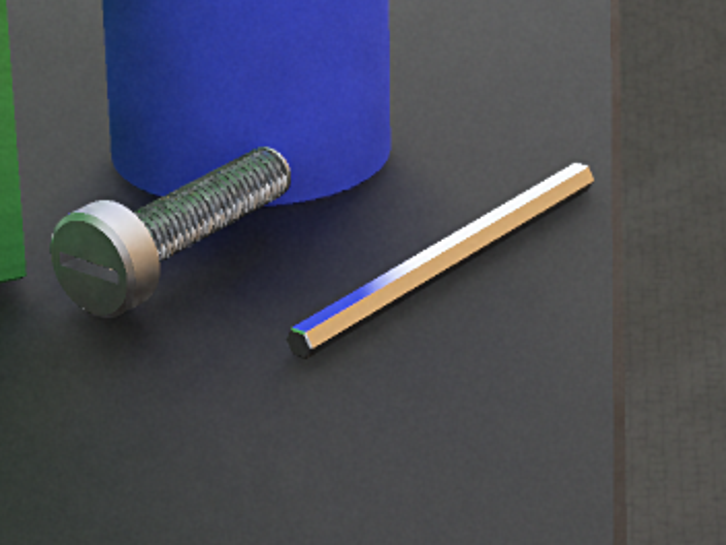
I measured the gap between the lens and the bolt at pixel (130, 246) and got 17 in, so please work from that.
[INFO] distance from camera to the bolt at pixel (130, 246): 17 in.
